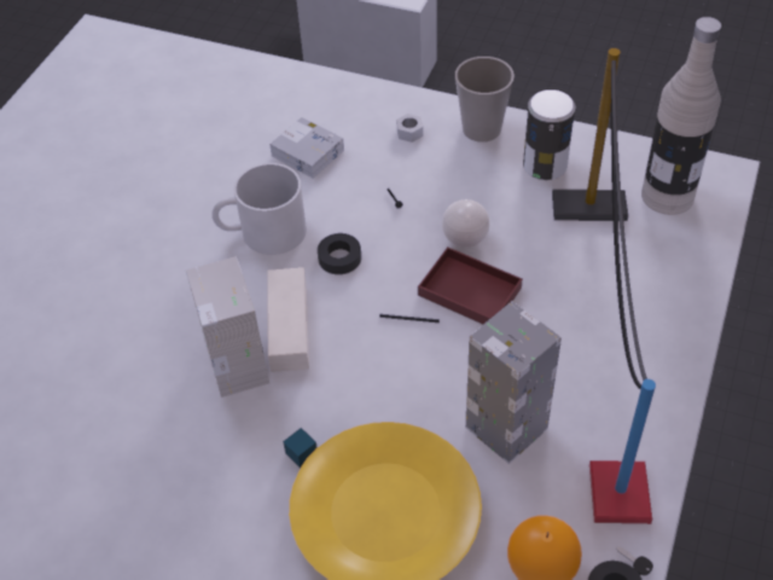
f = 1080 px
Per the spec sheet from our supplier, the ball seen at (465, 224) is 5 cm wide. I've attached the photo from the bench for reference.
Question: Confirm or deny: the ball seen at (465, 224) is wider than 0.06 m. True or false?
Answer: False.

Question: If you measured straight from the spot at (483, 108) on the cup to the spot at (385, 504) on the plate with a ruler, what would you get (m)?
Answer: About 0.49 m.

